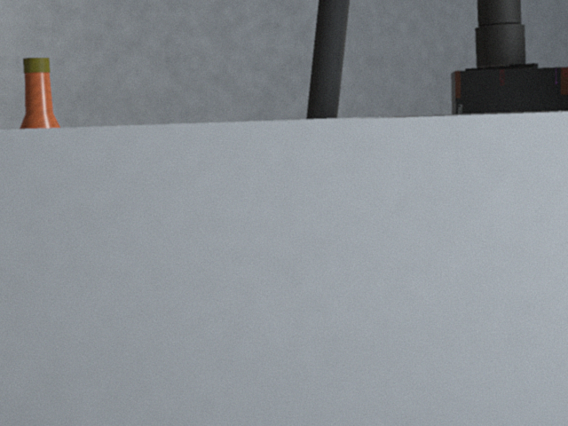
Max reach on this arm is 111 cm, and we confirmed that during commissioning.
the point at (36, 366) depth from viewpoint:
70.2 cm
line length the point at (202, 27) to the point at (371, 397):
328.3 cm
